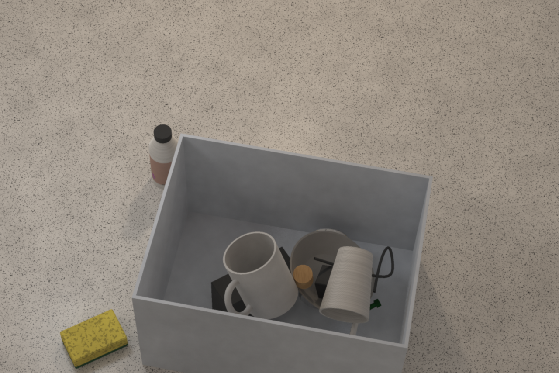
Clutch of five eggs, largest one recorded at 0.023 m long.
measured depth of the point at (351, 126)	2.2 m
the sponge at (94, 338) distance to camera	1.91 m
